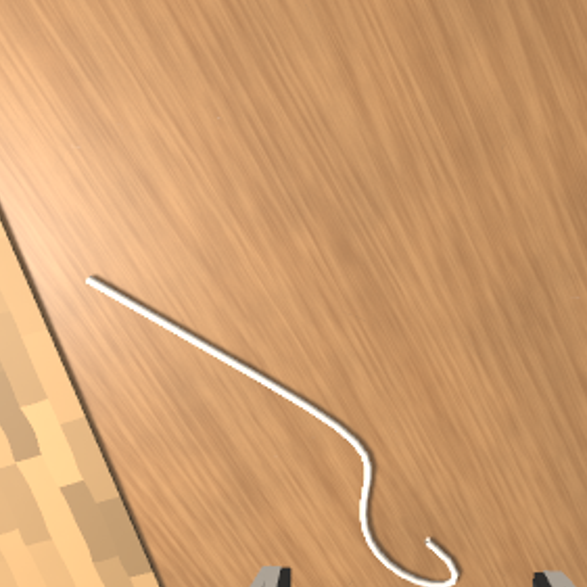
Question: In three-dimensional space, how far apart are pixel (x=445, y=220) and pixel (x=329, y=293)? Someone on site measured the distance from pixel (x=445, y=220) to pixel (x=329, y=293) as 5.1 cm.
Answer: 5.1 cm

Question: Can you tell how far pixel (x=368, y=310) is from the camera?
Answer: 20 cm

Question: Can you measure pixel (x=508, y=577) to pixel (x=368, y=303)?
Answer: 14.1 cm

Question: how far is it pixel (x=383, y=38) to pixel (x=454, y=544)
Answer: 20.1 cm

